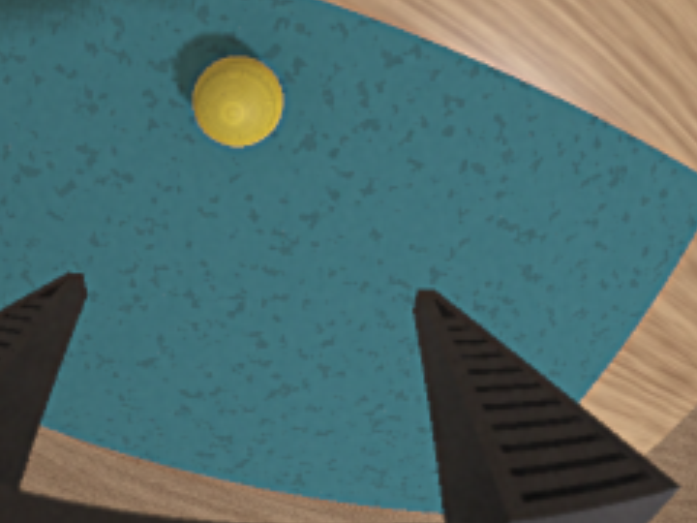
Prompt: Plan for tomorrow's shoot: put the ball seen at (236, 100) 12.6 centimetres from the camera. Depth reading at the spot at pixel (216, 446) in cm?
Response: 39.2

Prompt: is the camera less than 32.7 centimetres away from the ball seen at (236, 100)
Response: yes

